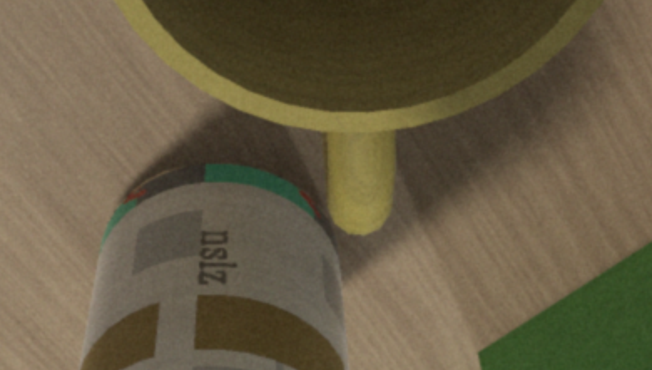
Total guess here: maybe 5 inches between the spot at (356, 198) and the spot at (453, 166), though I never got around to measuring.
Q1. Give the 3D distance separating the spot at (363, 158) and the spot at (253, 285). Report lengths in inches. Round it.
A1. 2 inches

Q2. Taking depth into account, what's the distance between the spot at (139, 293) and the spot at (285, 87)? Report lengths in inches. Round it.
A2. 3 inches

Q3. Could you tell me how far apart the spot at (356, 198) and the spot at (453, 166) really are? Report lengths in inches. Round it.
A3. 4 inches

